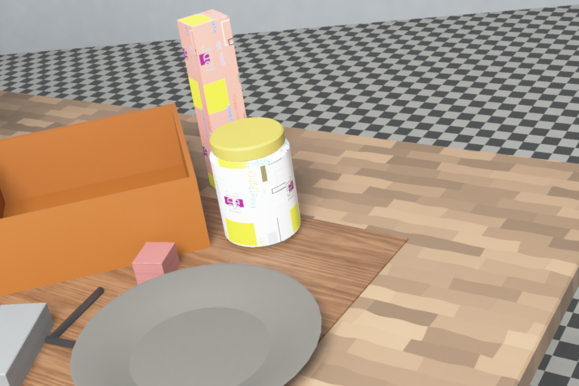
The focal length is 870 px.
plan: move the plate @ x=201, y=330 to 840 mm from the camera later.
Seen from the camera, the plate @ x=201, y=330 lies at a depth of 777 mm.
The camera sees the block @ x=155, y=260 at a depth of 846 mm.
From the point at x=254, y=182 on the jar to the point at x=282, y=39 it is 2780 mm.
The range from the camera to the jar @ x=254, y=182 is 849 mm.
